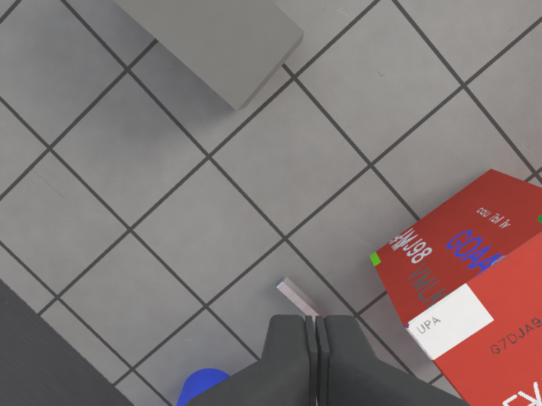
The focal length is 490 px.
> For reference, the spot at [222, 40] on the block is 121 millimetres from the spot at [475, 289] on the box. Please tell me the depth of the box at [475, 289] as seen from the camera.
About 156 millimetres.
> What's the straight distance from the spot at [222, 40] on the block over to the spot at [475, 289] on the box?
121 millimetres.
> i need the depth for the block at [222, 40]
About 177 millimetres.
